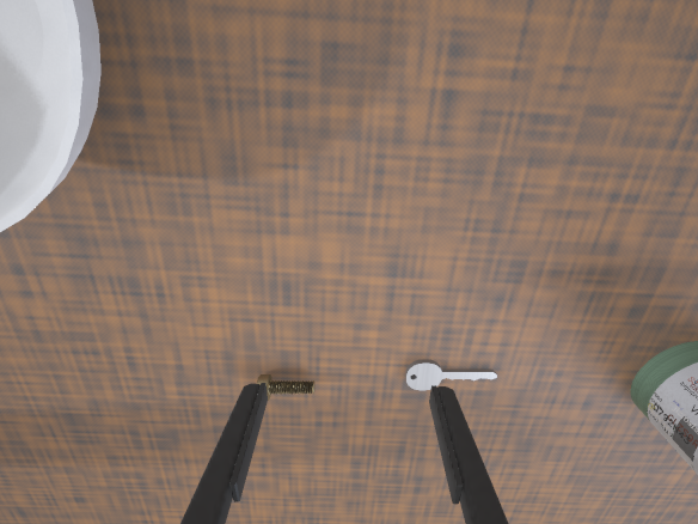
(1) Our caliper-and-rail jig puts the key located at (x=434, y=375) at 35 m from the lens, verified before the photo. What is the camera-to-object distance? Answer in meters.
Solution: 35 m can't be right. It looks like about 0.218 m.
